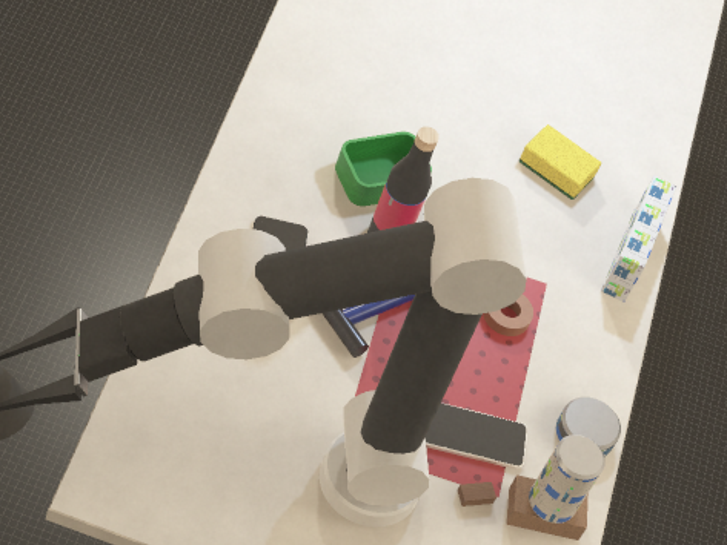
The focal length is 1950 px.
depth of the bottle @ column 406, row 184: Relative to the camera, the bottle @ column 406, row 184 sits at a depth of 2.69 m.
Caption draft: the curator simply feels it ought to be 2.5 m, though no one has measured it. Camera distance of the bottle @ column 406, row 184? The depth at the bottle @ column 406, row 184 is 2.69 m.
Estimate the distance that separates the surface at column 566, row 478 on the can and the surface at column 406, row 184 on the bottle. The surface at column 566, row 478 on the can and the surface at column 406, row 184 on the bottle are 0.48 m apart.
